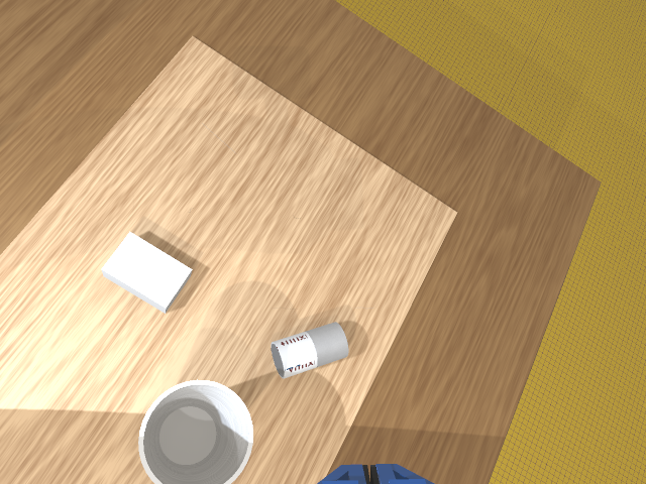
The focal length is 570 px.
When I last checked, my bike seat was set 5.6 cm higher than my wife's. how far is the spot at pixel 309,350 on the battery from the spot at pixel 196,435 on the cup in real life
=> 11.5 cm
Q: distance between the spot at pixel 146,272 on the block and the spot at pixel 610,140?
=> 151.1 cm
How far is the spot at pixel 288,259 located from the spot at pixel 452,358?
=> 18.9 cm
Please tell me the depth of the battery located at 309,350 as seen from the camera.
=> 48.9 cm
